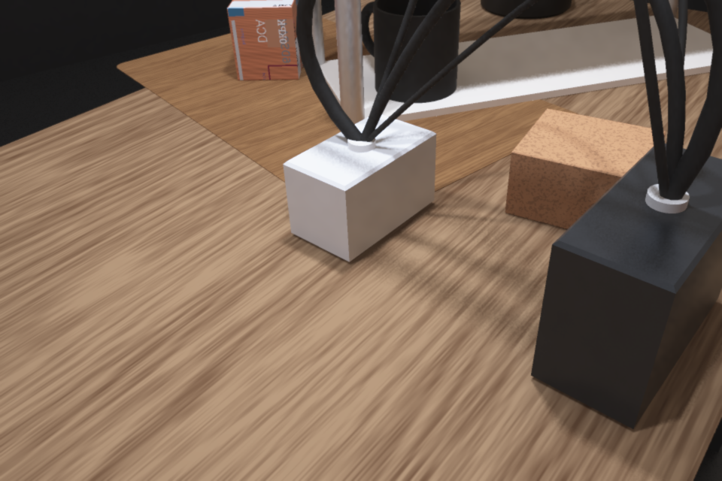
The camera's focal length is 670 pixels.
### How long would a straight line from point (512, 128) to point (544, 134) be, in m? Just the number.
0.12

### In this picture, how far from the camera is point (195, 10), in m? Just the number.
3.225

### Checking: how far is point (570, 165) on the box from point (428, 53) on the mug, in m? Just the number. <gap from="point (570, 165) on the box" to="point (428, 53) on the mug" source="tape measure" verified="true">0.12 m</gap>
0.12

